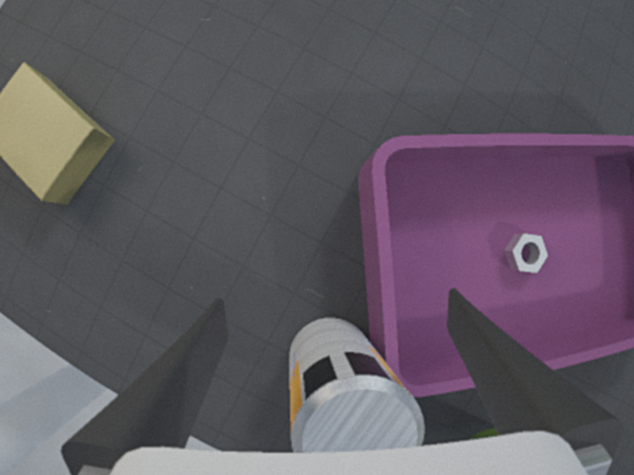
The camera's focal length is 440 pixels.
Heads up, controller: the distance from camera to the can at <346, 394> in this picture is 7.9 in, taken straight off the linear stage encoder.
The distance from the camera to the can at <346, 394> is 7.9 in.
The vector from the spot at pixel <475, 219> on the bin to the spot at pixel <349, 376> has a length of 9 in.
